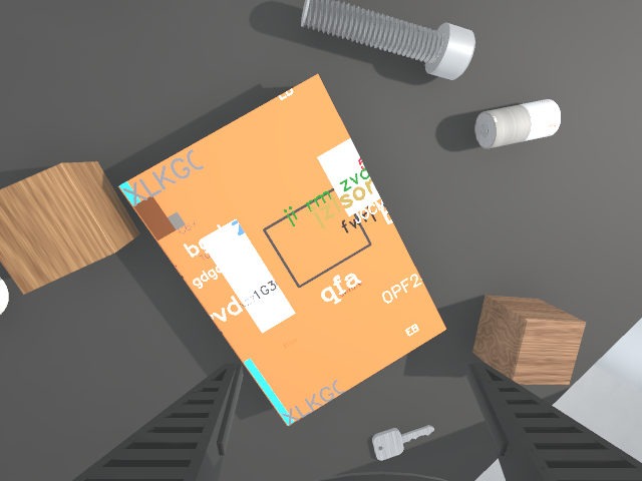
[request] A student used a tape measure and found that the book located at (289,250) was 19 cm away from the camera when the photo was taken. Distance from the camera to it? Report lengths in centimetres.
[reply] 19
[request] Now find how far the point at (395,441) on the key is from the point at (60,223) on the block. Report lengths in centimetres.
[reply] 21.8
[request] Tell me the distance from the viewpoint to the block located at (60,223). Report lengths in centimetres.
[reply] 15.2
